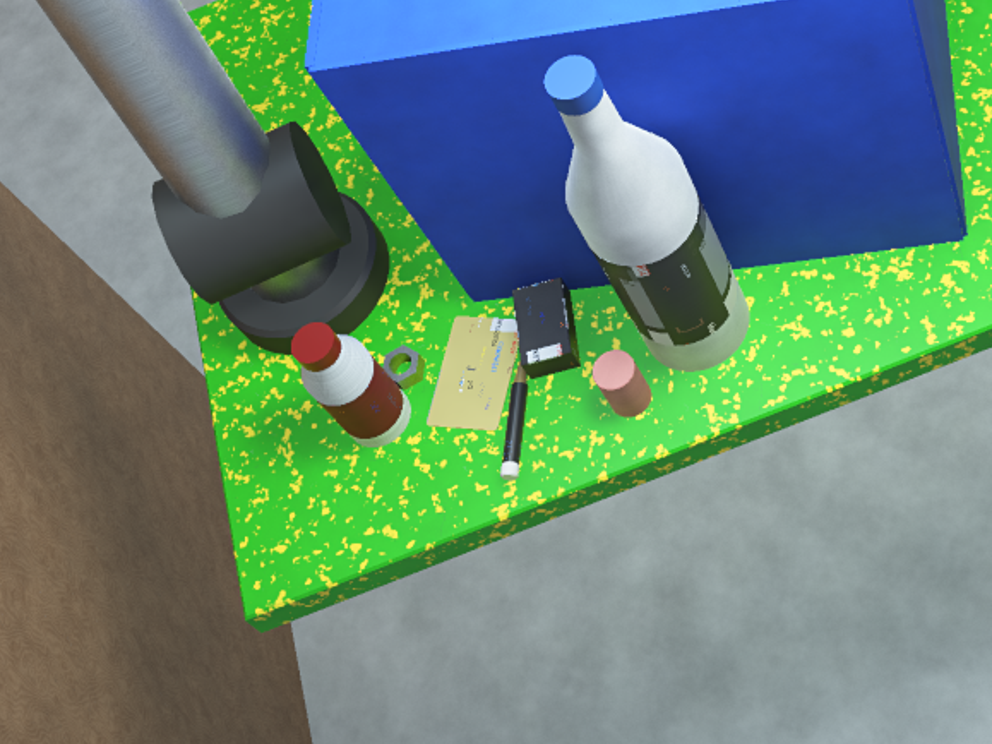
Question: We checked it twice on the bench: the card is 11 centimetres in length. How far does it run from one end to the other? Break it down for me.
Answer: Actual span = 11.0 cm (from the question)
So the length is 11.0 cm.
